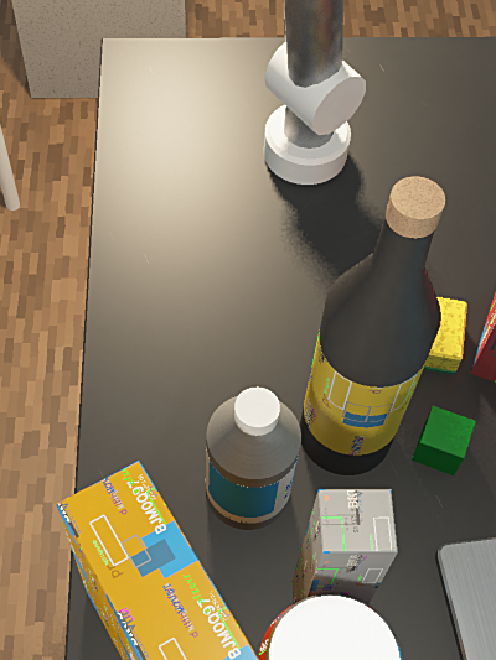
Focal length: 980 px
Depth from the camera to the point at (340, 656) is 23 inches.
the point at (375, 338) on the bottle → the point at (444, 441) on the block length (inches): 7
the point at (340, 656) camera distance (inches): 23
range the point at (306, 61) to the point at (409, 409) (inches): 12
